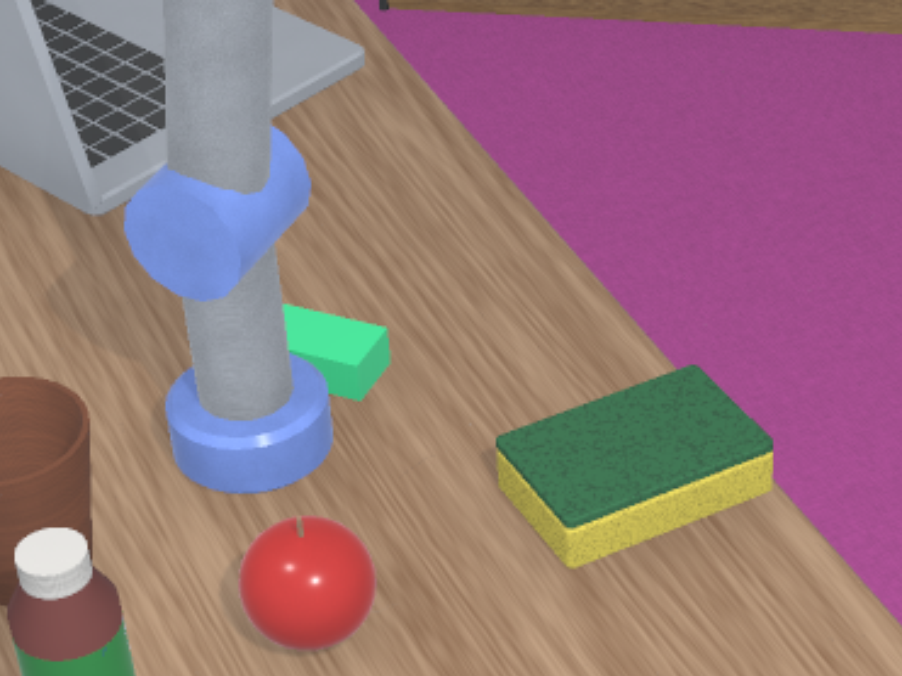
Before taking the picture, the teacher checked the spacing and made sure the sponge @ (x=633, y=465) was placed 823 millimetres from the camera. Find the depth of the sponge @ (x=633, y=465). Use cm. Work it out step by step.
Depth ≈ 82.3 cm, as given
No estimate is needed, so the answer is 82.3 cm.
